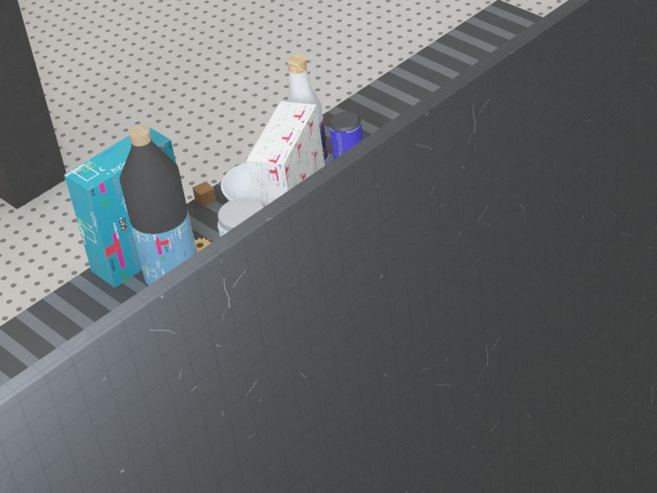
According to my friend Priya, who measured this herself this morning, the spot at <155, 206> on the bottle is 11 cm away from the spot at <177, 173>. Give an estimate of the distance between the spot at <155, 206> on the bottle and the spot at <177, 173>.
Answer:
You said it's 11 cm.
